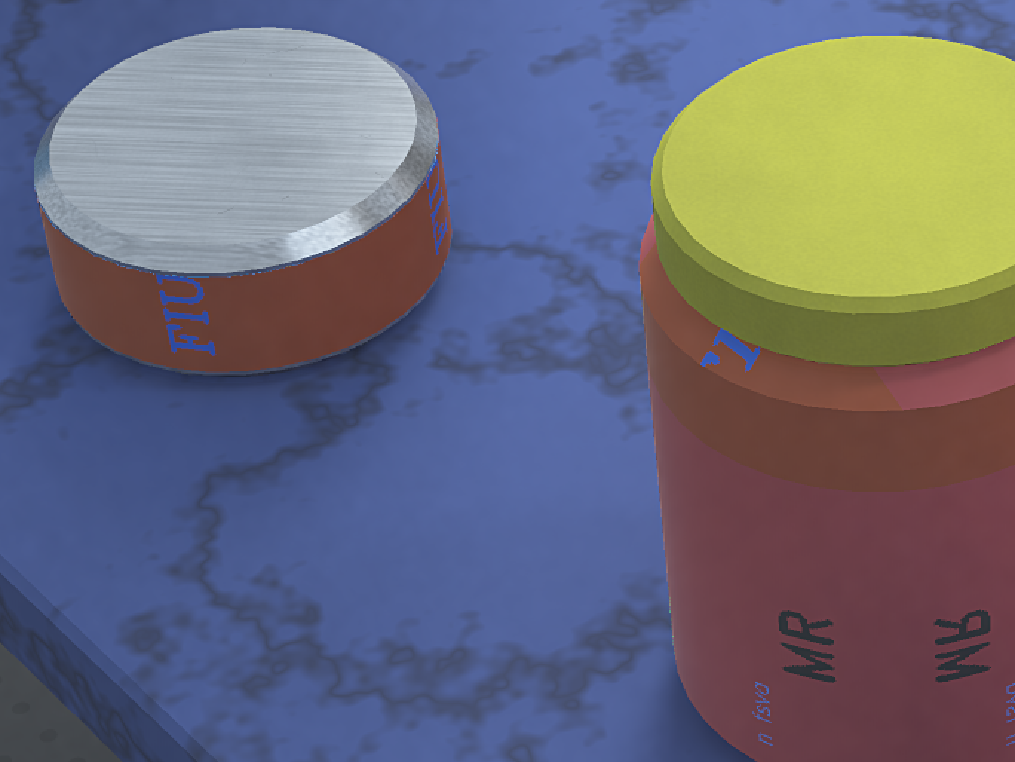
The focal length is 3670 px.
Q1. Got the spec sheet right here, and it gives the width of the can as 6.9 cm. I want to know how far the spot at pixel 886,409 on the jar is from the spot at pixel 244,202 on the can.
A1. Straight line: 17.1 cm.

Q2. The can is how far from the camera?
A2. 62.9 cm.

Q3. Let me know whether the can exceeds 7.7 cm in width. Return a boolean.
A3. False

